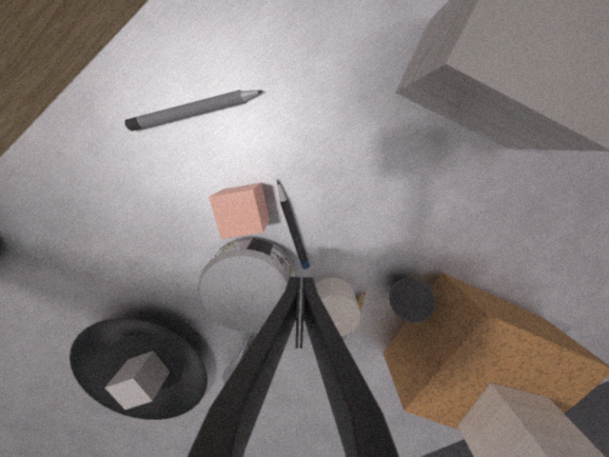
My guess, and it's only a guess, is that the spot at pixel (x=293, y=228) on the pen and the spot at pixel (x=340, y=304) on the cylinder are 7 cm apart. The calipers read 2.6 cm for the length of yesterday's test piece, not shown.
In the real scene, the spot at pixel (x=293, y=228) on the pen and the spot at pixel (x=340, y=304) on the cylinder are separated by 8 cm, point to point.
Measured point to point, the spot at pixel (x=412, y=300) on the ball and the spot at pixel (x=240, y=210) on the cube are 16 cm apart.
